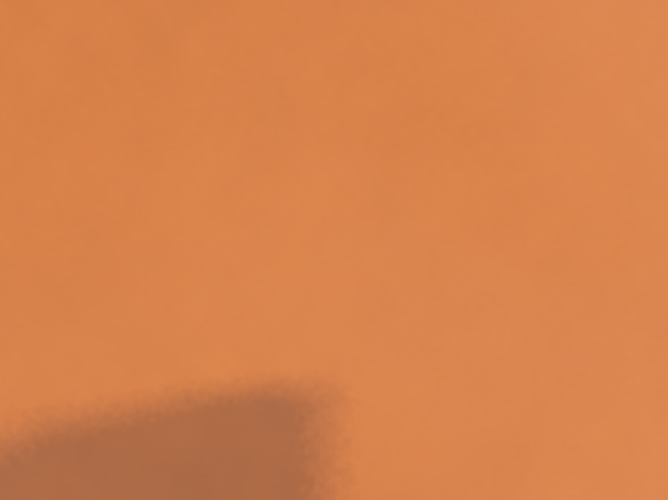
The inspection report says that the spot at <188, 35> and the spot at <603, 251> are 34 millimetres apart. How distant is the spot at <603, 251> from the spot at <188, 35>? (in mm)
34 millimetres
